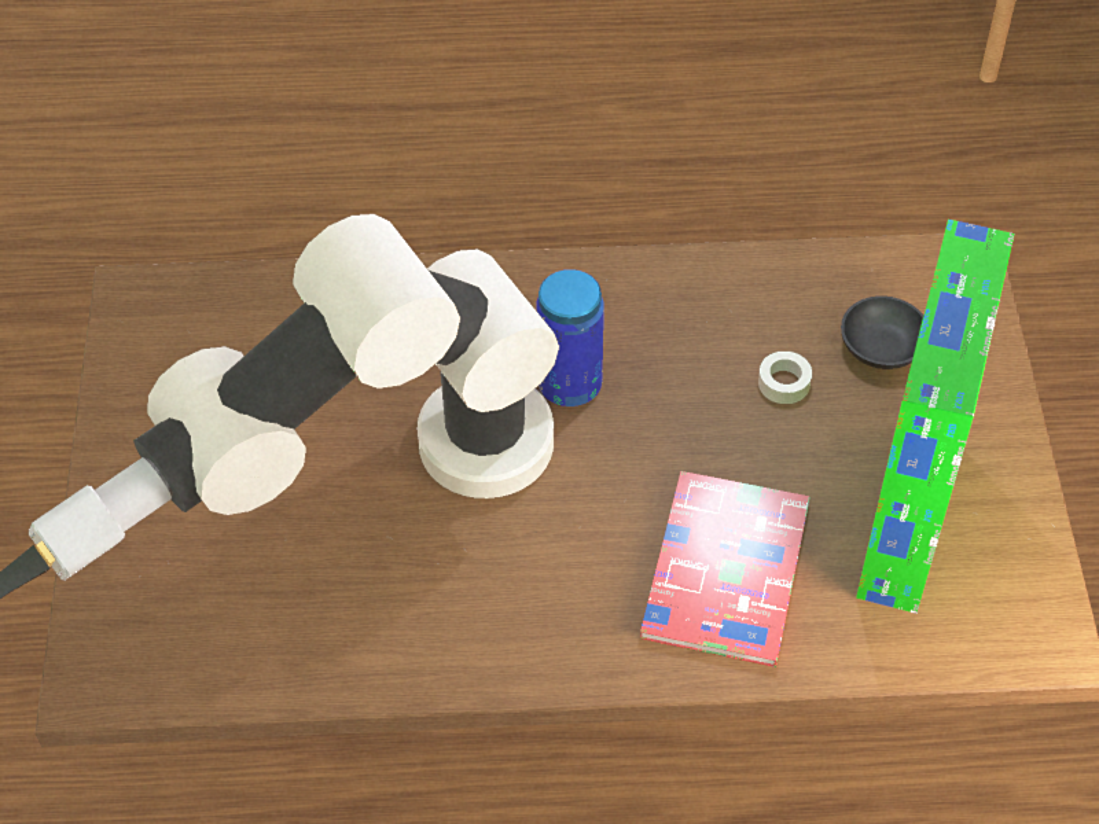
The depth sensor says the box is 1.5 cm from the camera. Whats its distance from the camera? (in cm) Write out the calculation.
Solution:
1.5 cm can't be right, so I'll go by the picture.
Actual span ~ 5.5 cm
Opposite edges: (902, 407), (970, 424)
Span in pixels = sqrt((970 - 902)**2 + (424 - 407)**2) = 70 px
Focal length ~ 1900 px
Depth = focal length * actual span / span in pixels = 1900 * 5.5 / 70 = 149.3 cm
